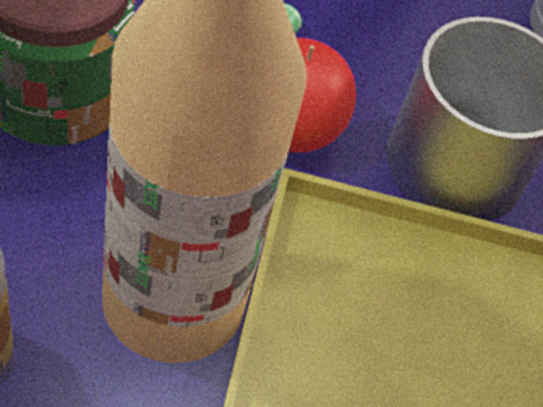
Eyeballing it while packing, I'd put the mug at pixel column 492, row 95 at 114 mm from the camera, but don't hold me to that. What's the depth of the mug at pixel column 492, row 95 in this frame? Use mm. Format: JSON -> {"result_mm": 645}
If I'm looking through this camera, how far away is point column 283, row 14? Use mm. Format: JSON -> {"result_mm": 382}
